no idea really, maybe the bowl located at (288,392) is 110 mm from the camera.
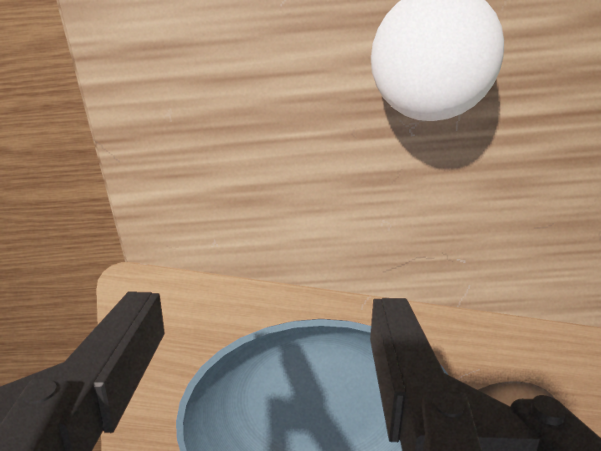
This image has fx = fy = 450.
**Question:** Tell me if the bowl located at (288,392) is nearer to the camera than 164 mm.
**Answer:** No.

